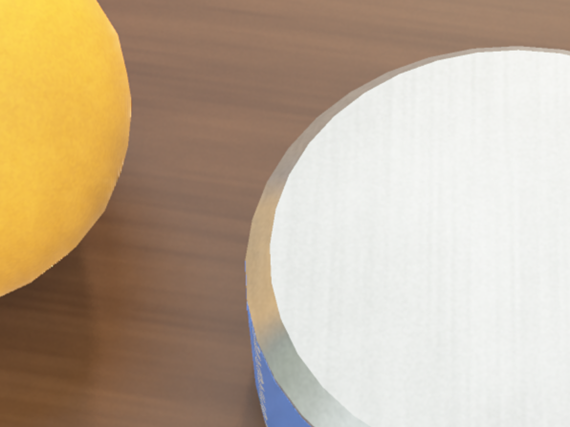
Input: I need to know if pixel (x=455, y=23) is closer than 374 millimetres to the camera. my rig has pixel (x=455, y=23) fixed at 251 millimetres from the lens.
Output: Yes.
